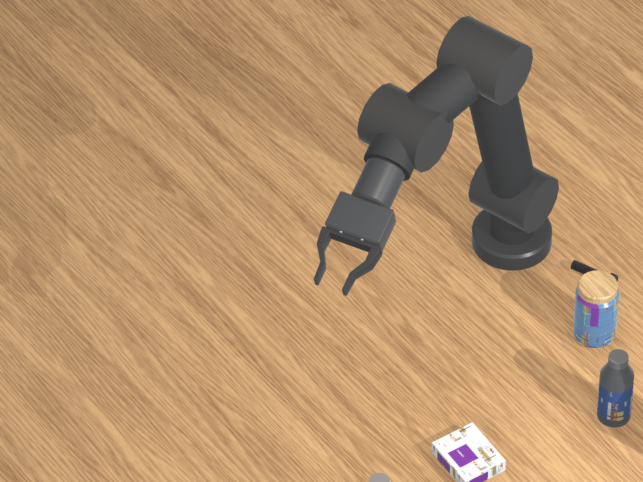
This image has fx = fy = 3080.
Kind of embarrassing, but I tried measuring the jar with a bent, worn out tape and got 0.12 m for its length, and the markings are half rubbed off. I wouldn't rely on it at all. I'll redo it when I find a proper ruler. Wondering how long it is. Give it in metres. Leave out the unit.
0.13

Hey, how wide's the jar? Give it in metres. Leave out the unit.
0.07

